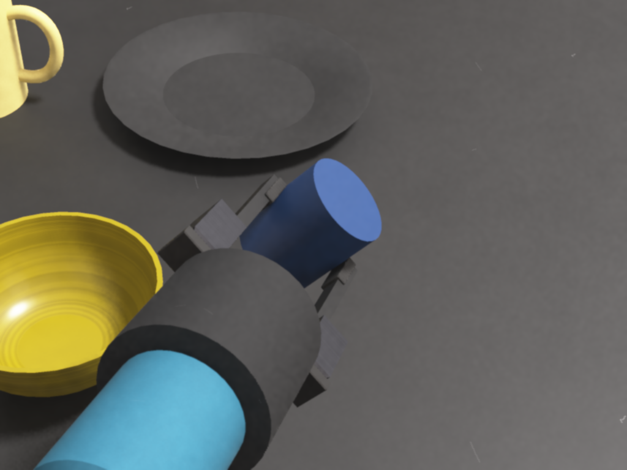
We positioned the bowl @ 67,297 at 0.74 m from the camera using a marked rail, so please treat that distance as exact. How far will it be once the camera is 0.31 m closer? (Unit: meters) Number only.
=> 0.43
